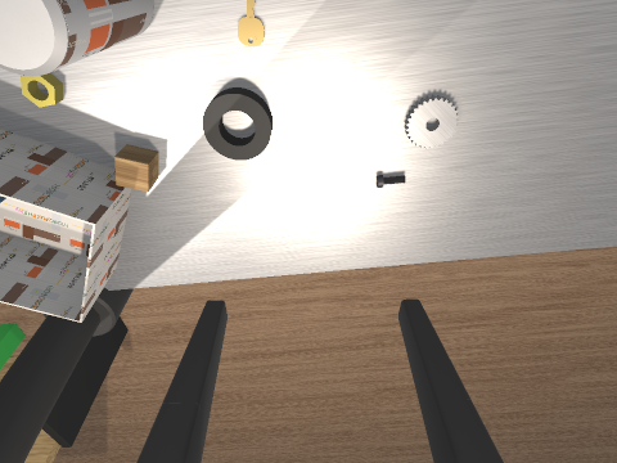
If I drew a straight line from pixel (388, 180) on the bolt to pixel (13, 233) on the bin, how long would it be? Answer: 41 cm.
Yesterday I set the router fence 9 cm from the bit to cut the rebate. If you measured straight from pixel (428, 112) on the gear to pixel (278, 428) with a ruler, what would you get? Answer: 237 cm.
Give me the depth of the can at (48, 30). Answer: 17 cm.
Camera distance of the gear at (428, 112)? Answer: 32 cm.
